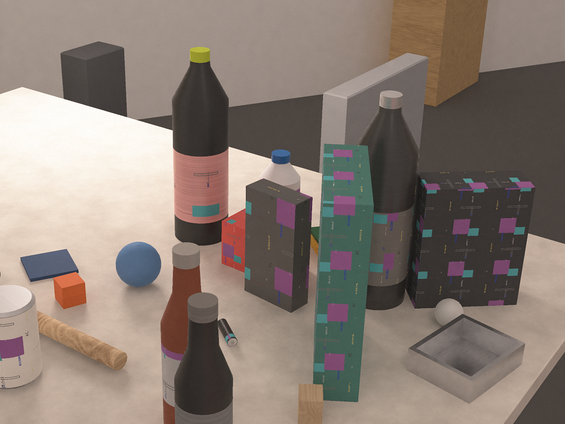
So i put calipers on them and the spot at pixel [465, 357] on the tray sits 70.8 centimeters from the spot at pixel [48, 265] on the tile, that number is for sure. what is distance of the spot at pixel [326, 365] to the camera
About 125.7 centimeters.
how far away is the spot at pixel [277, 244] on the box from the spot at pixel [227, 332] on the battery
About 16 centimeters.
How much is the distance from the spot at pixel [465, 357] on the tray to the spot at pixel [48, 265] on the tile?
70.8 centimeters.
